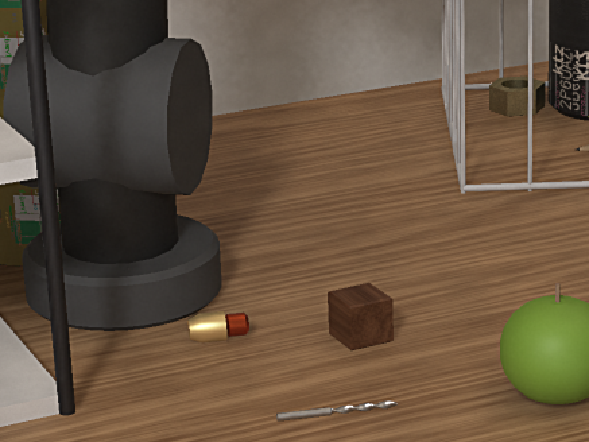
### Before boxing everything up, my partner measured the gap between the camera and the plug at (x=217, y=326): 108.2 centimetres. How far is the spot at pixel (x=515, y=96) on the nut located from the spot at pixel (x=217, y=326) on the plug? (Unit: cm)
About 44.1 centimetres.

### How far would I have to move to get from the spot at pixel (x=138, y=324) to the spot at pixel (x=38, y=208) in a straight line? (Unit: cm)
About 12.7 centimetres.

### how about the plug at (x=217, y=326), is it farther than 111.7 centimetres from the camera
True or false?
False.

